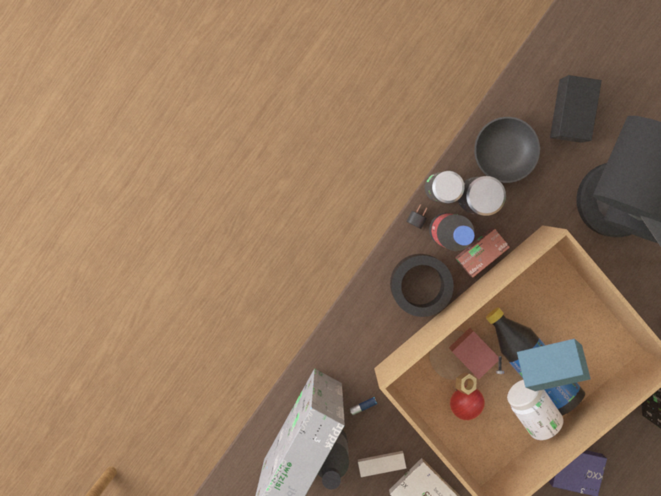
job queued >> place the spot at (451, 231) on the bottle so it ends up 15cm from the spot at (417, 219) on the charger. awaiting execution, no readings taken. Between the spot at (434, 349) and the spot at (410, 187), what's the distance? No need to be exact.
76cm.
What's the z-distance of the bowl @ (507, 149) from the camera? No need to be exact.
165cm.
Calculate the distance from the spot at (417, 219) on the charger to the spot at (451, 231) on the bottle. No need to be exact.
17cm.
